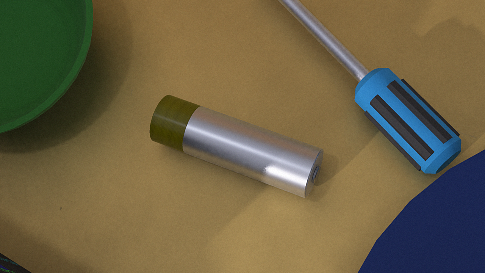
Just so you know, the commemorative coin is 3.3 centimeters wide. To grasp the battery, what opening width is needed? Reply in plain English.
Something like 2 centimeters.
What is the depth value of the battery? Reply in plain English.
Depth: 28.8 centimeters.
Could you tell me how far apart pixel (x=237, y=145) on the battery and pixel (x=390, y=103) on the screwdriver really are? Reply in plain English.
Estimated: 6.3 centimeters.
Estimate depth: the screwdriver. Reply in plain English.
The screwdriver sits about 28.4 centimeters away.
